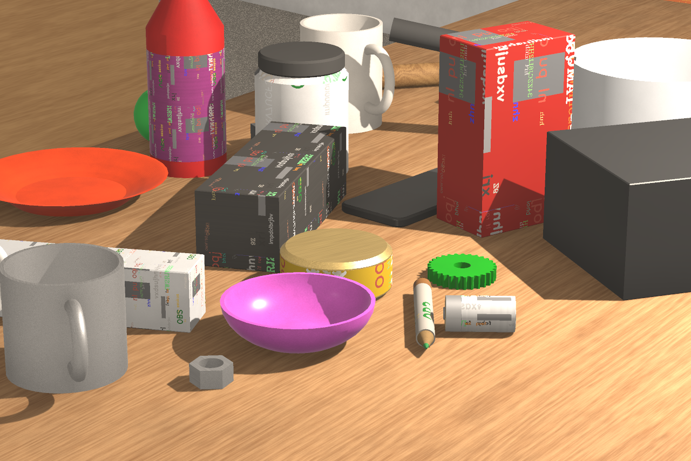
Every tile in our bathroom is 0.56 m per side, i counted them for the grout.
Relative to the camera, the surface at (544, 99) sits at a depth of 1.52 m.
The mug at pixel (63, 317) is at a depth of 1.22 m.
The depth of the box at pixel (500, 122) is 1.5 m.
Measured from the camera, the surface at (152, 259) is 1.34 m away.
